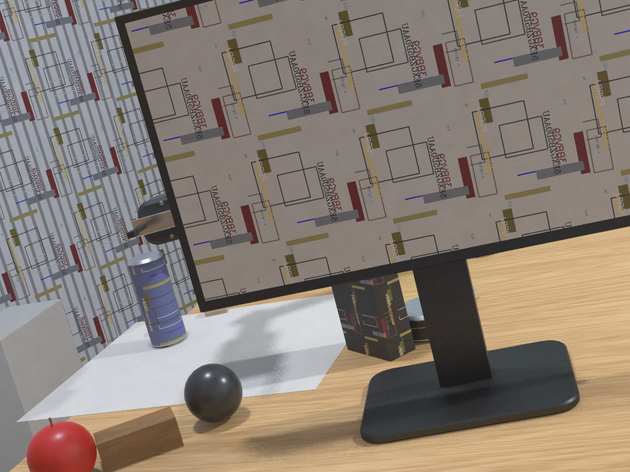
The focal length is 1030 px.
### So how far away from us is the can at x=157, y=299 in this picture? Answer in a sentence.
In camera coordinates, the can at x=157, y=299 has a depth of 1473 millimetres.

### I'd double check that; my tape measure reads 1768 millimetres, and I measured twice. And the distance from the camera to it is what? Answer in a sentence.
The camera is separated from the can at x=157, y=299 by 1768 millimetres.

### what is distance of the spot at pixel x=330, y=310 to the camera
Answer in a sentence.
The distance from the camera to the spot at pixel x=330, y=310 is 1764 millimetres.

